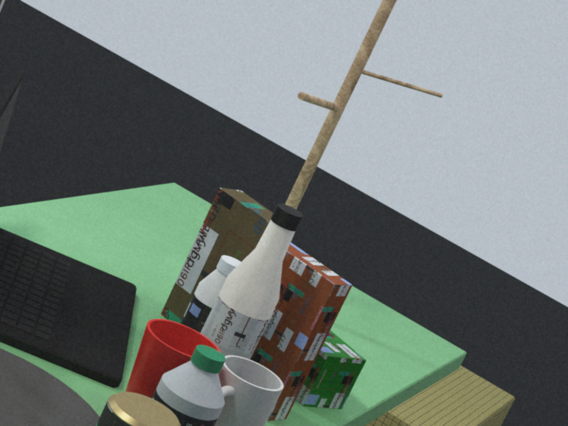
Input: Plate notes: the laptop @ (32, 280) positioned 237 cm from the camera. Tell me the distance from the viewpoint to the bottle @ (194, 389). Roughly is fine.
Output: 194 cm
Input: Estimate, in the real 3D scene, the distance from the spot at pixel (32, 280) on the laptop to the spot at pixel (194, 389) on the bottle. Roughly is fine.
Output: 51 cm
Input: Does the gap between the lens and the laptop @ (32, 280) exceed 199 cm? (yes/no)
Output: Yes
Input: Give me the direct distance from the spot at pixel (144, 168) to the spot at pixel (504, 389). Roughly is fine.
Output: 170 cm
